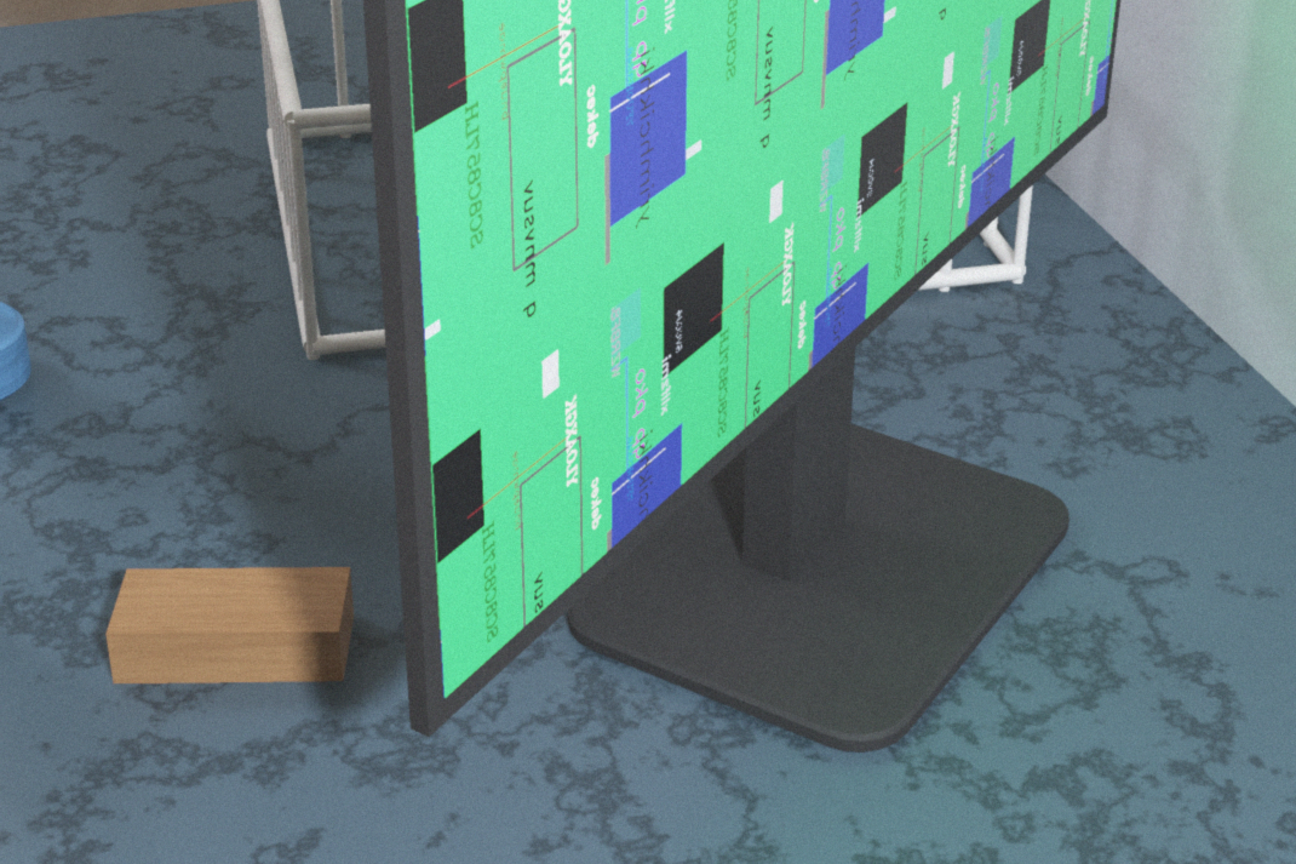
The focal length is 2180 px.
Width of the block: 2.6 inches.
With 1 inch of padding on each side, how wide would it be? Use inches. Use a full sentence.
That comes to 4.6 inches.
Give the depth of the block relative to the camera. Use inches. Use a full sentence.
Relative to the camera, the block sits at a depth of 47.4 inches.
